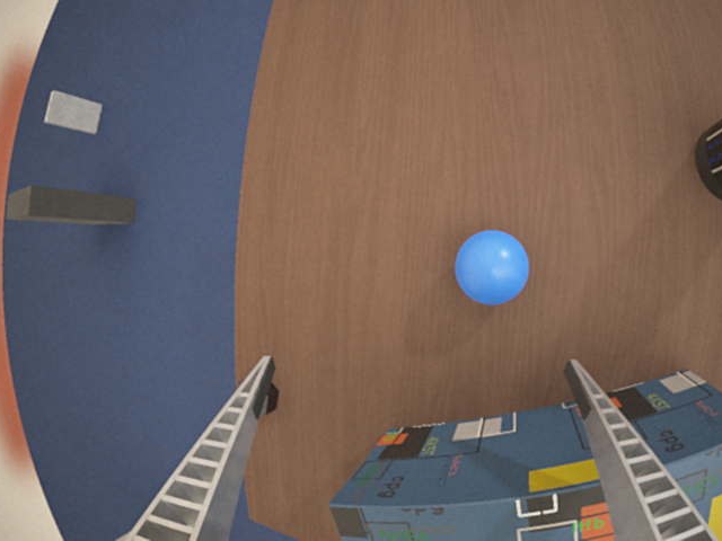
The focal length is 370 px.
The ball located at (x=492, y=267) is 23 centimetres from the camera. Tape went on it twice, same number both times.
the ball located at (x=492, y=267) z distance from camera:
23 centimetres
